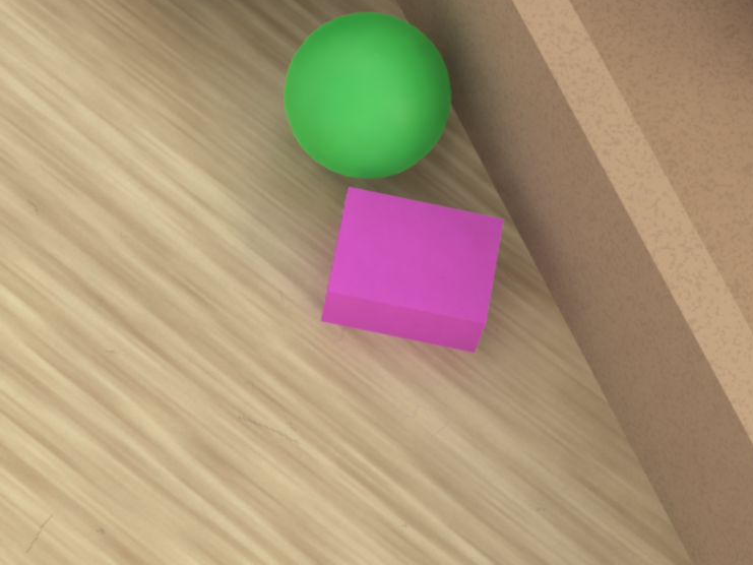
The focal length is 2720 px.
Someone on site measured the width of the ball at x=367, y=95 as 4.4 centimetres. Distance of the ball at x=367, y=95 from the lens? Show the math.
Actual size = 4.4 cm (your figure)
Opposite edges: (308, 36), (425, 153)
Size in pixels = sqrt((425 - 308)^2 + (153 - 36)^2) = 165 px
Depth = focal length * actual size / size in pixels = 2720 * 4.4 / 165 = 72.5 cm
